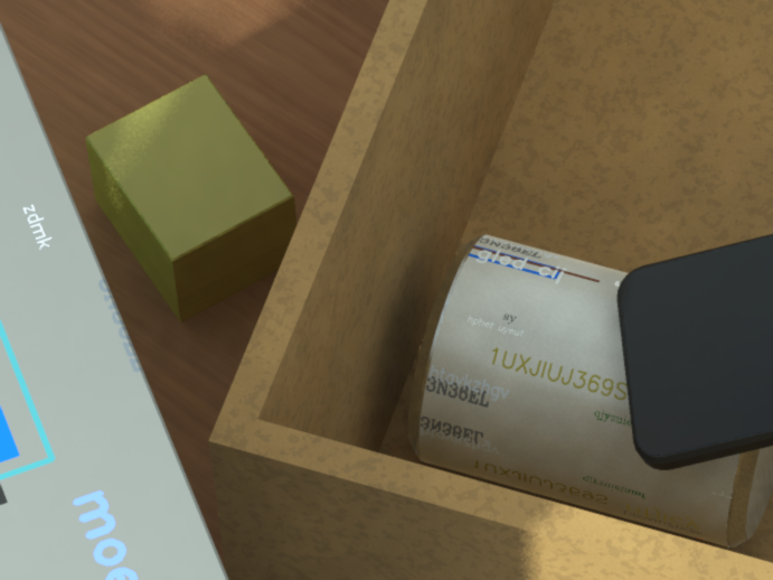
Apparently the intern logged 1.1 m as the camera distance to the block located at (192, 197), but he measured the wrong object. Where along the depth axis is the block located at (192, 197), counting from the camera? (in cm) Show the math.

Physical size ≈ 5.6 cm
Opposite edges: (125, 243), (260, 149)
Size in the image = √((260 - 125)² + (243 - 149)²) = 165 px
Focal length ≈ 5170 px
Depth = focal length × physical size / size in the image = 5170 × 5.6 / 165 = 175.5 cm
